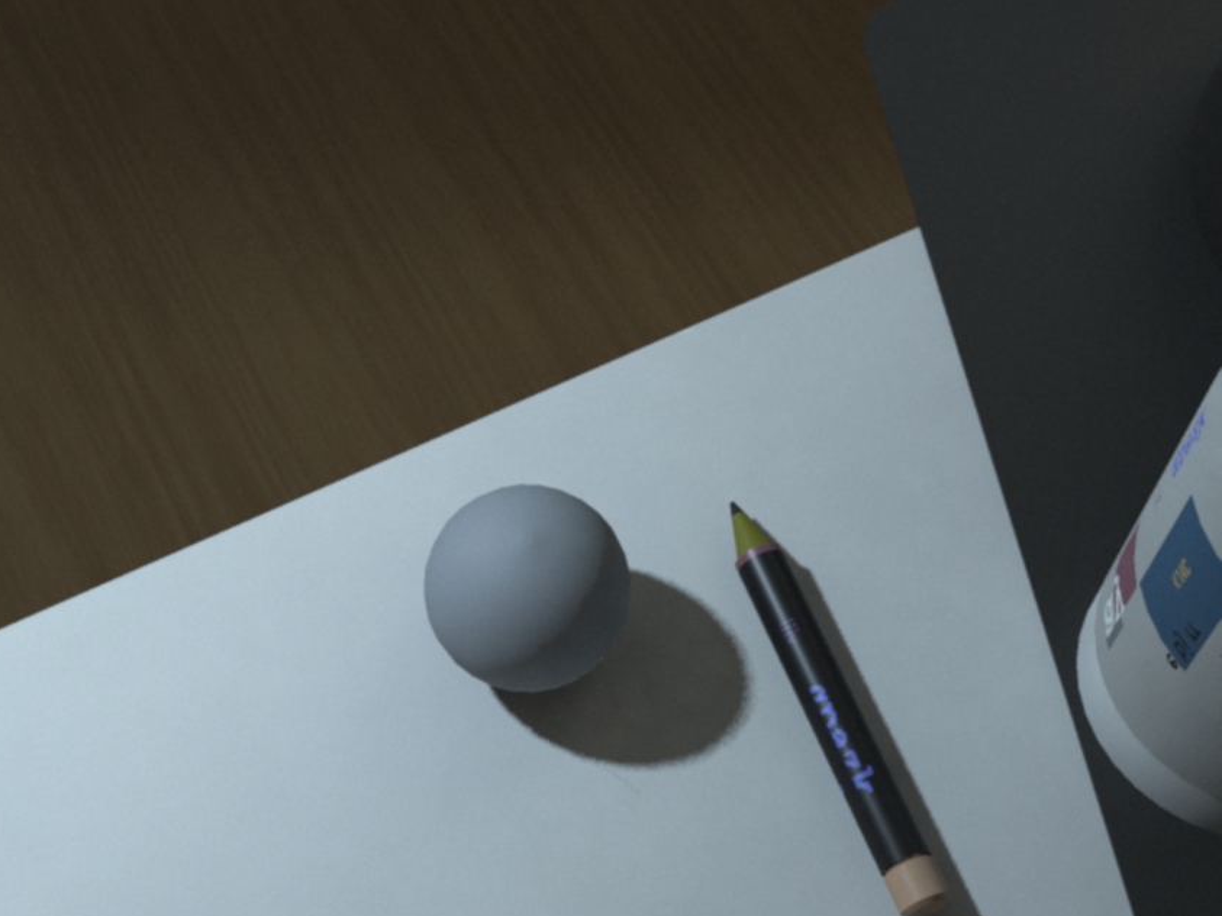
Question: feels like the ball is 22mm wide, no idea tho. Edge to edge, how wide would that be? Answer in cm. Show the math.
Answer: Depth ≈ 39.0 cm
Edges: (424, 587), (629, 587)
Size in the image = 629 - 424 = 205 px
Focal length ≈ 2070 px
True size = depth × size in the image / focal length = 39.0 × 205 / 2070 = 3.9 cm
